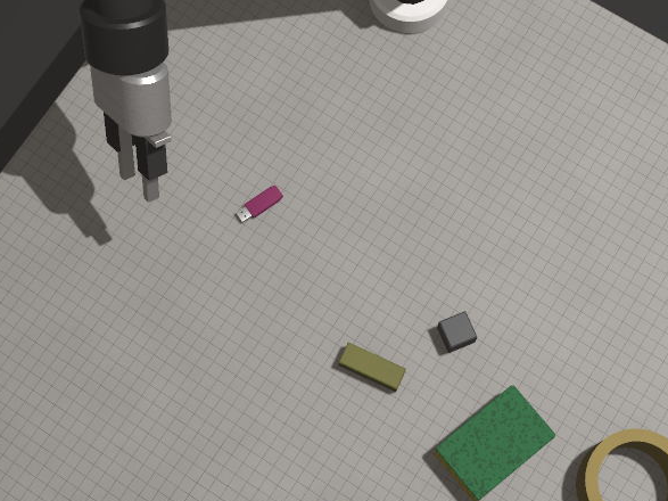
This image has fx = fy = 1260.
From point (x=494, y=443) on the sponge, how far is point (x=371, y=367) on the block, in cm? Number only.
13.7
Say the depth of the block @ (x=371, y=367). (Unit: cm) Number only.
121.4
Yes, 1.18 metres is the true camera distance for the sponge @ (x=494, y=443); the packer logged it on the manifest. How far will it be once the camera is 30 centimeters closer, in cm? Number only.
88
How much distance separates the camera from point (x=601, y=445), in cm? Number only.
116.4
